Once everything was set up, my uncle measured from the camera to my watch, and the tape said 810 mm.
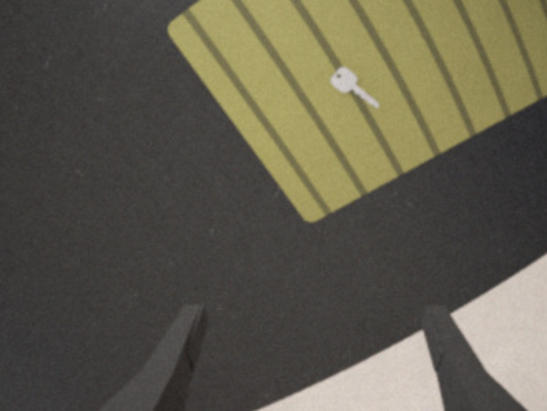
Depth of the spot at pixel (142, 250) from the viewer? Roughly 497 mm.
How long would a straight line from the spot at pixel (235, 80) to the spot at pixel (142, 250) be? Roughly 242 mm.
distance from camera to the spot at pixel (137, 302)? Roughly 539 mm.
